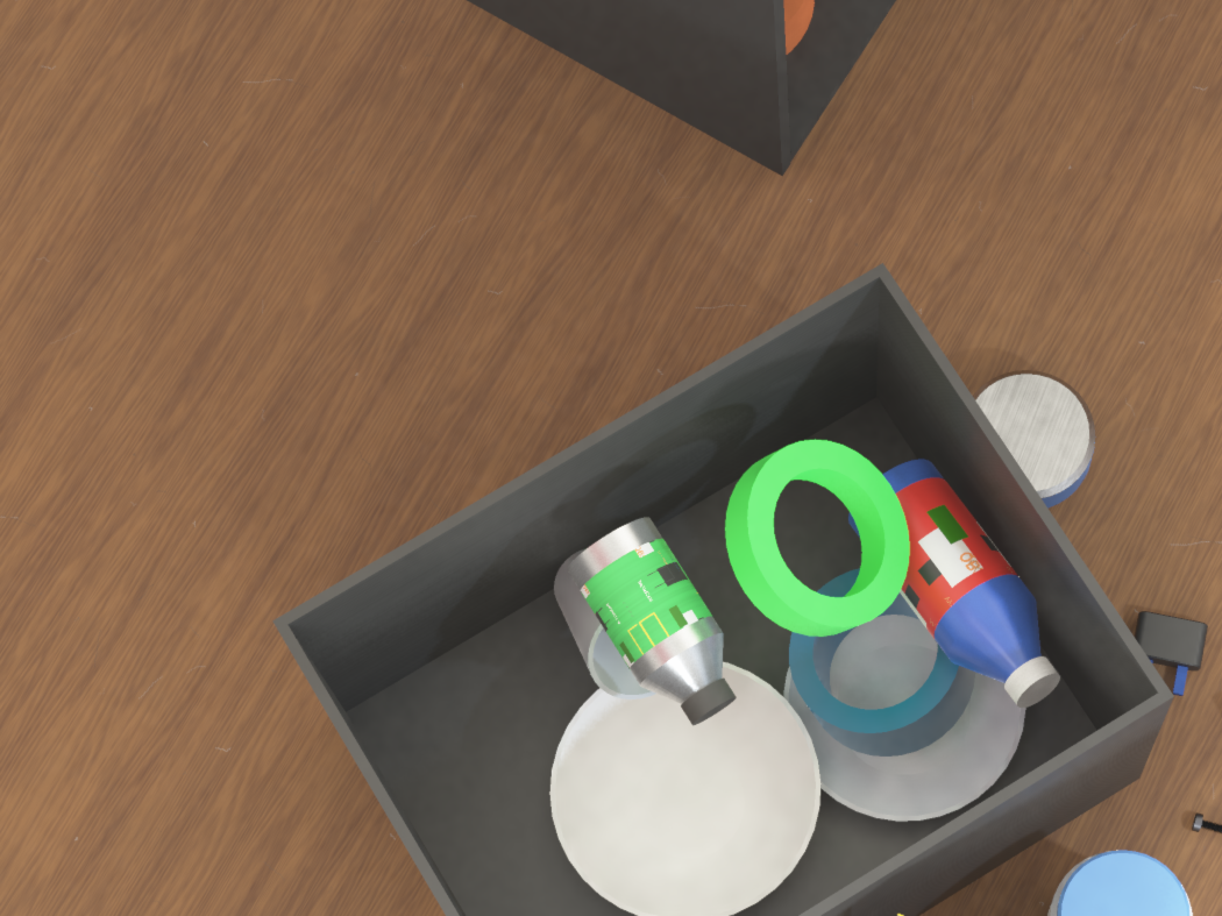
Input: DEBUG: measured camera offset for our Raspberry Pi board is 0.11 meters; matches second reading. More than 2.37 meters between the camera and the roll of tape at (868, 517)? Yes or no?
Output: no
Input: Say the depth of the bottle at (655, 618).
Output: 1.84 meters
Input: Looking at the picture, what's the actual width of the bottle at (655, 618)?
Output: 0.06 meters
